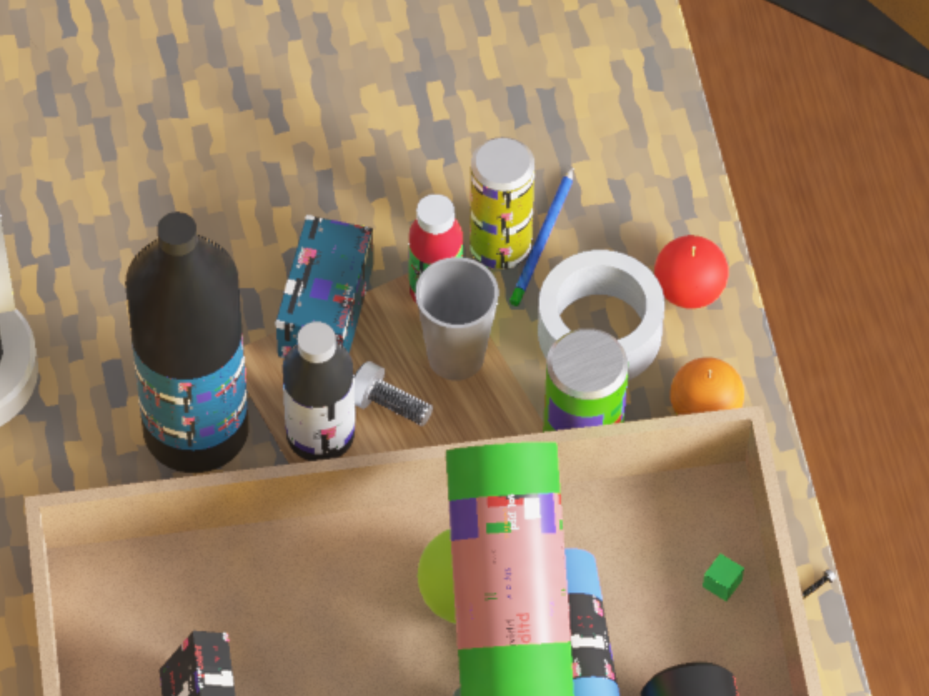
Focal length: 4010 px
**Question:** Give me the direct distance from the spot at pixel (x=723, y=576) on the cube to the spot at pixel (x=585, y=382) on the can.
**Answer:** Roughly 0.6 feet in a straight line.

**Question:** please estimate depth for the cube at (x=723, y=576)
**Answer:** About 10.7 feet from the camera.

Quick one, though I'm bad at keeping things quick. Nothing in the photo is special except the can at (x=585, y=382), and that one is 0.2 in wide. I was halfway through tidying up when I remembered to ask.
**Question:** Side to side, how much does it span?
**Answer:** 0.2 in can't be right. It looks like about 0.2 feet.

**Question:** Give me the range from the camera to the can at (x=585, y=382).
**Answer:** Approximately 10.6 feet.

